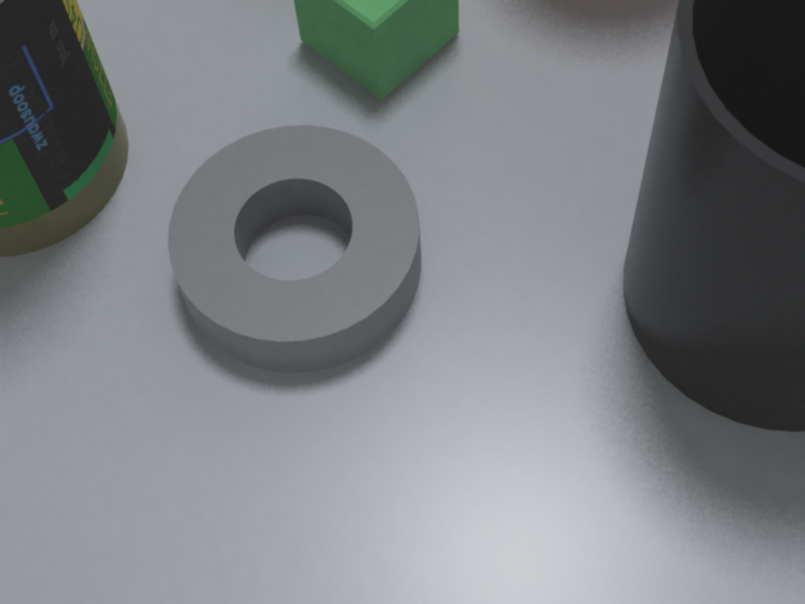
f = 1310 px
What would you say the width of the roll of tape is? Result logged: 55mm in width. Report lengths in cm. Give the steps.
Real size: about 5.5 cm (your figure)
Answer: 5.5 cm
